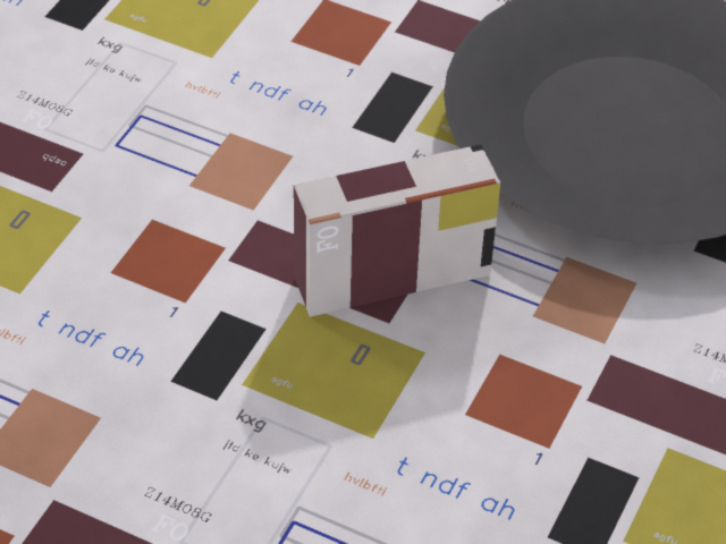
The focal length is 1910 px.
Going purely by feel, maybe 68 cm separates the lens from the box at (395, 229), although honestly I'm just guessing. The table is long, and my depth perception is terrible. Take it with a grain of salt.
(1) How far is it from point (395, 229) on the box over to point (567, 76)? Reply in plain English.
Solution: The distance from point (395, 229) on the box to point (567, 76) is 17.9 cm.
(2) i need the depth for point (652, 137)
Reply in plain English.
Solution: The range from the camera to point (652, 137) is 94.5 cm.
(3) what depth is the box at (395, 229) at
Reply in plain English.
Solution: Relative to the camera, the box at (395, 229) sits at a depth of 84.1 cm.
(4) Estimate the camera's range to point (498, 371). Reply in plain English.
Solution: Along the camera's viewing axis, point (498, 371) is 85.1 cm out.
